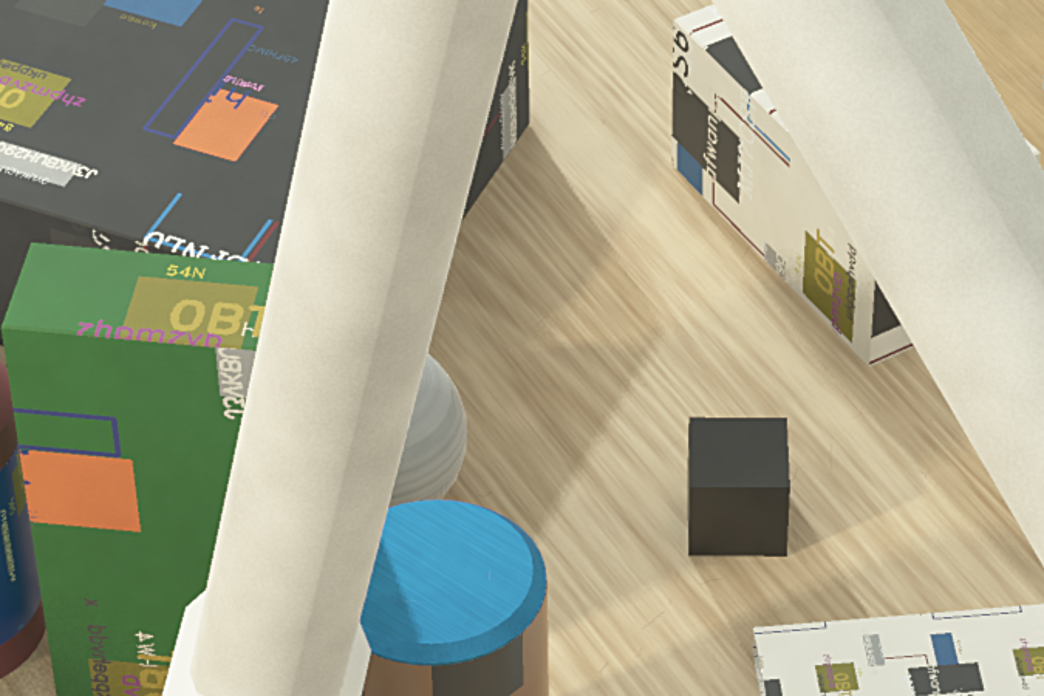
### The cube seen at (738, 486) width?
about 0.03 meters

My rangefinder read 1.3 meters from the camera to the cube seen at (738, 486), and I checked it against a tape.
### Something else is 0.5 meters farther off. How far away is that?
1.8 meters

